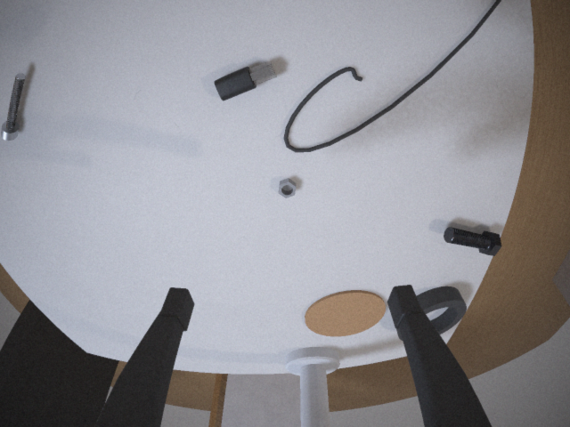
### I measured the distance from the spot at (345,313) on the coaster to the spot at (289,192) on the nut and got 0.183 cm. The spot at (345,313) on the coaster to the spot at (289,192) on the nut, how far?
That 0.183 cm doesn't fit this picture. I'd estimate 0.183 m.

